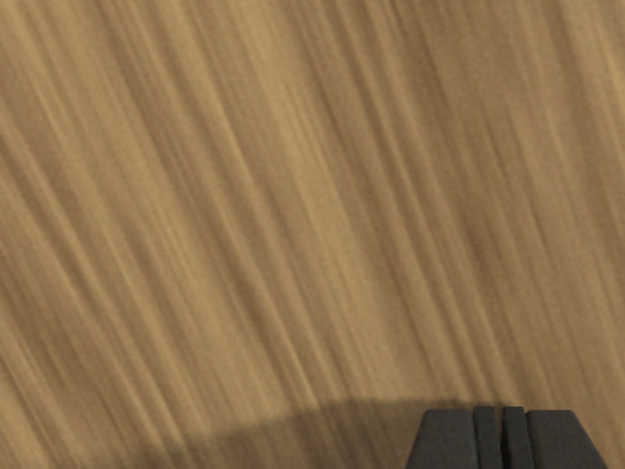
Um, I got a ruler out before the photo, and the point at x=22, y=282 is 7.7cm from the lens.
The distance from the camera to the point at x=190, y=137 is 7cm.
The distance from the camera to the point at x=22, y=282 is 7.7cm.
